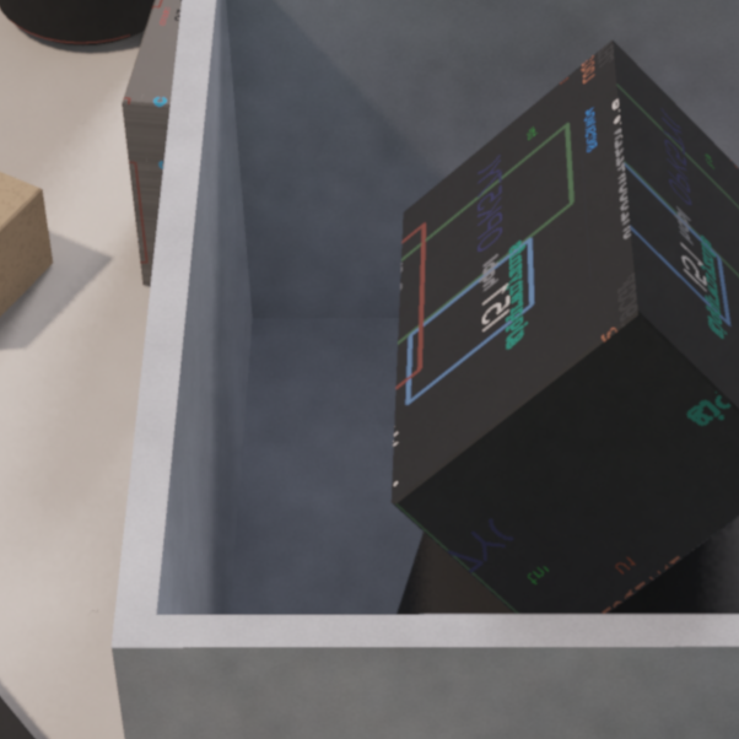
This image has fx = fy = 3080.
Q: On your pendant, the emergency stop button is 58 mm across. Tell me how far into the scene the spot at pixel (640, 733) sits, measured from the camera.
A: 799 mm.
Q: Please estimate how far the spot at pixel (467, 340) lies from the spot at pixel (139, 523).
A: 109 mm.
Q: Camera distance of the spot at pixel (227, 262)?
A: 1001 mm.
